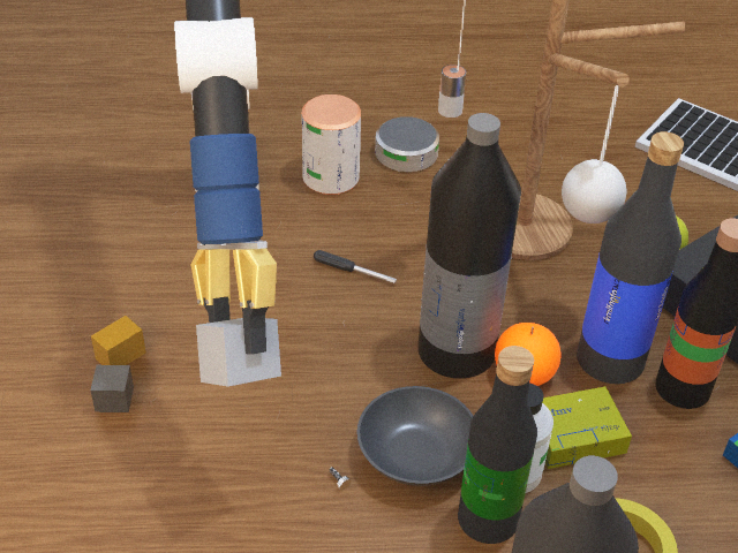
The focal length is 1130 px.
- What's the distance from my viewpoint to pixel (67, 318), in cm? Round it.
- 128 cm
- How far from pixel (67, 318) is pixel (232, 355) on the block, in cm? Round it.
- 38 cm
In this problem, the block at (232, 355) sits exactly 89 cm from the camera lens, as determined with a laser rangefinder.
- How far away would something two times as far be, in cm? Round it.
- 178 cm
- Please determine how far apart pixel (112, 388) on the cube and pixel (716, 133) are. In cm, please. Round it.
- 81 cm
